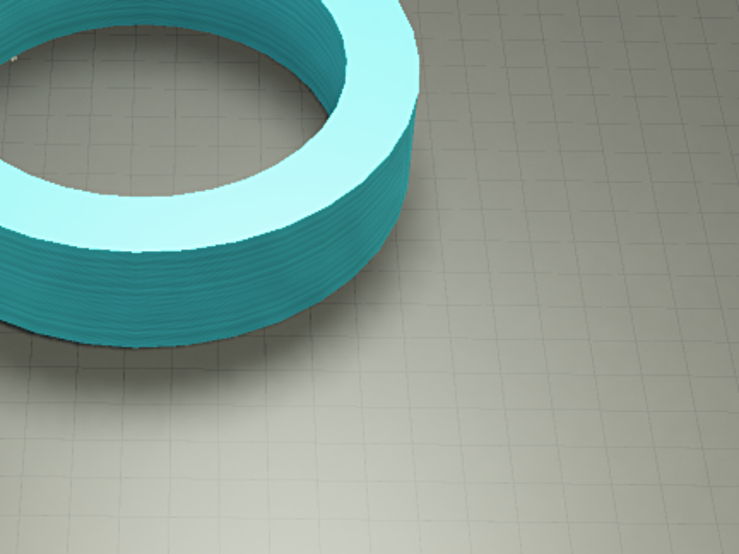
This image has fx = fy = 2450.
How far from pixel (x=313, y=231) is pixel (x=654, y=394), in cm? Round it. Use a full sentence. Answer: Measured in 3D, the distance from pixel (x=654, y=394) to pixel (x=313, y=231) is 7 centimetres.
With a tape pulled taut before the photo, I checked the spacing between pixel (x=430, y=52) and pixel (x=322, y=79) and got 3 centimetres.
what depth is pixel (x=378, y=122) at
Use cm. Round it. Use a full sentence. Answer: Pixel (x=378, y=122) is at a depth of 47 centimetres.
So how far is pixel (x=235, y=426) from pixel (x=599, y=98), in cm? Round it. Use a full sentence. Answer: Measured point to point, pixel (x=235, y=426) and pixel (x=599, y=98) are 12 centimetres apart.
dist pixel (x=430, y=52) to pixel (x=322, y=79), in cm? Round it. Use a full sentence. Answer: Measured point to point, pixel (x=430, y=52) and pixel (x=322, y=79) are 3 centimetres apart.
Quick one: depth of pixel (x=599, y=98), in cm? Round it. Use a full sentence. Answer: Relative to the camera, pixel (x=599, y=98) sits at a depth of 52 centimetres.
